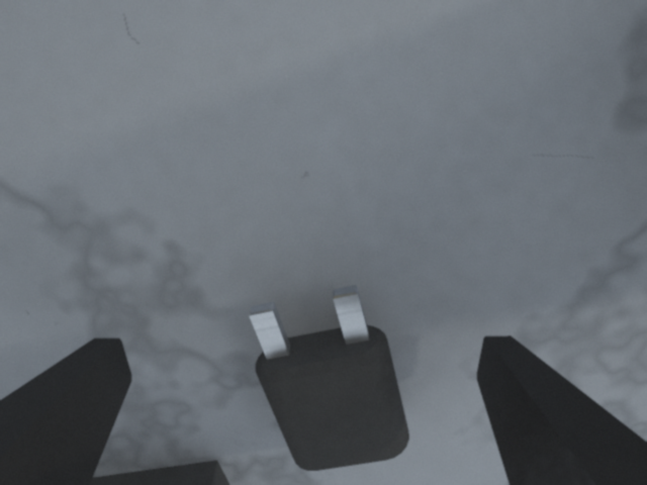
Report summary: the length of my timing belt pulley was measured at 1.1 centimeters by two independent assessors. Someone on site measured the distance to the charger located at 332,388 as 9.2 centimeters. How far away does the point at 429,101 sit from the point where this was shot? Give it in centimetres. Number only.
7.8
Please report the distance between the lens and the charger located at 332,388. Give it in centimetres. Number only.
9.2
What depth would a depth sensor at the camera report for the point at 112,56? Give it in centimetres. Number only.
7.5
